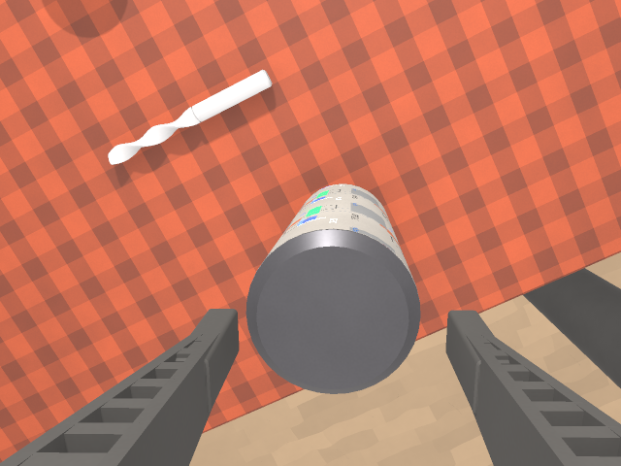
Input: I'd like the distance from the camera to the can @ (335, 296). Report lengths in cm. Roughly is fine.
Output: 13 centimeters
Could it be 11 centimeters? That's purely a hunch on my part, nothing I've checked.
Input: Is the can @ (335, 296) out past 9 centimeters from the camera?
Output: yes
